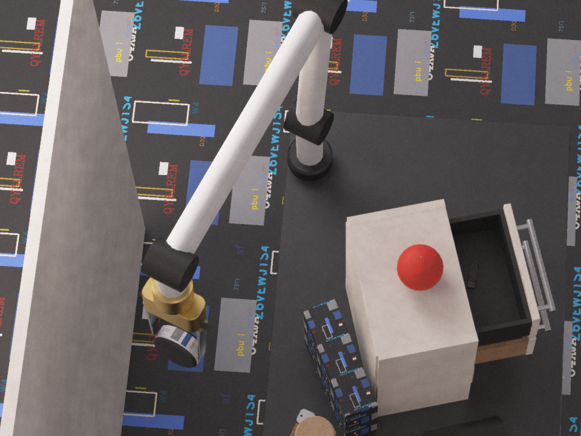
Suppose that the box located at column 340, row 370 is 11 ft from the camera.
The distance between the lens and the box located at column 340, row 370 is 11 ft.
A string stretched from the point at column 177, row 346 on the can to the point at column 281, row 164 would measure 4 ft.
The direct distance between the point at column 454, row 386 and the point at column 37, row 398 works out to 2 ft.
